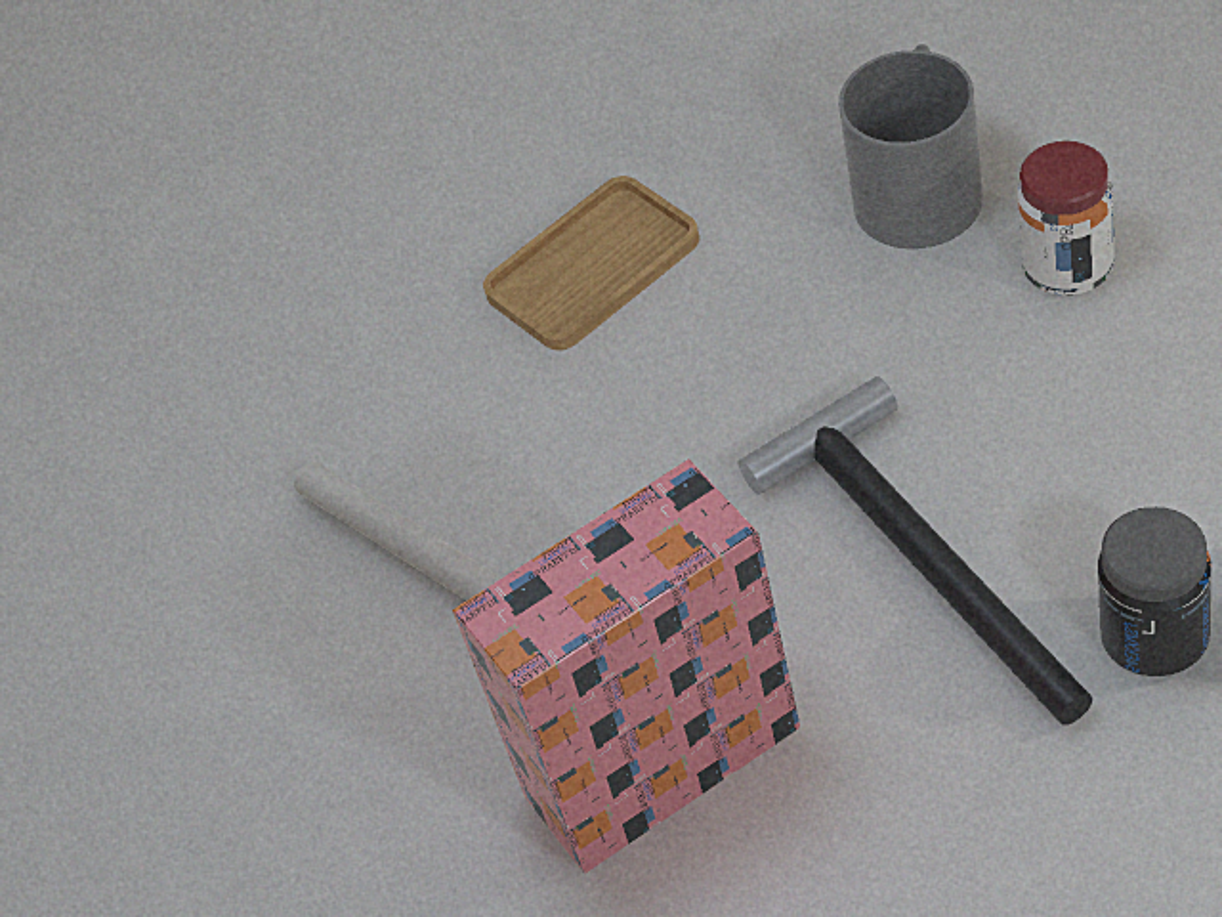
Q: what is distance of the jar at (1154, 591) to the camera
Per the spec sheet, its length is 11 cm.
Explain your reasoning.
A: Real span = 11.0 cm (given)
Edges: (1155, 507), (1155, 675)
Span in pixels = 675 - 507 = 168 px
Focal length ≈ 2570 px
Distance = focal length × real span / span in pixels = 2570 × 11.0 / 168 = 168.3 cm
